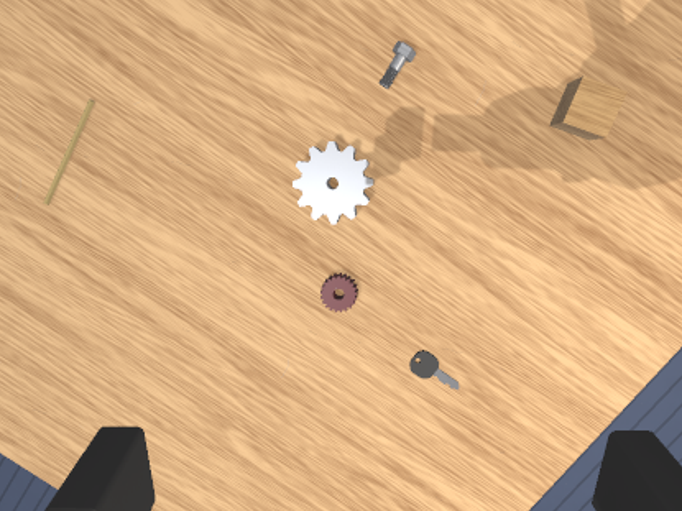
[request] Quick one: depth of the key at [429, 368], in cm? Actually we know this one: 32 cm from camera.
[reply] 32 cm
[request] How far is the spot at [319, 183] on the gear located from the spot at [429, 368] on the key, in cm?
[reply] 13.2 cm
